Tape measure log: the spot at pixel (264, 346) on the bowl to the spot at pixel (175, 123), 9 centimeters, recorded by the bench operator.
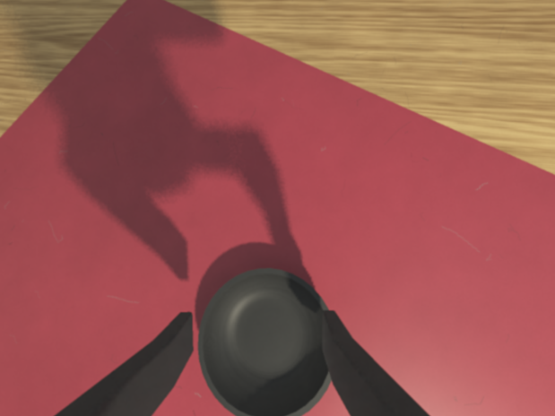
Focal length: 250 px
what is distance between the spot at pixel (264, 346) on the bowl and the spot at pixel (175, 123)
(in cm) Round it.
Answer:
9 centimeters
